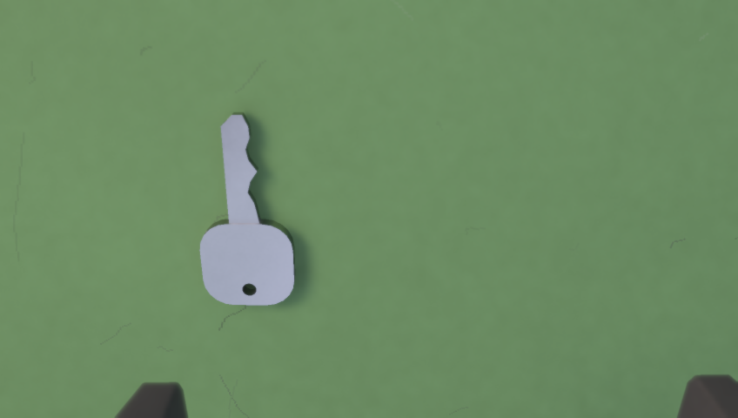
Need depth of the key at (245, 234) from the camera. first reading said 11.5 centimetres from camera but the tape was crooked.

roughly 16.6 centimetres

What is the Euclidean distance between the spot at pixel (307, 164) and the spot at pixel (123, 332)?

roughly 7.9 centimetres

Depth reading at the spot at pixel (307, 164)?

roughly 16.2 centimetres

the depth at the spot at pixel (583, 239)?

roughly 17.2 centimetres

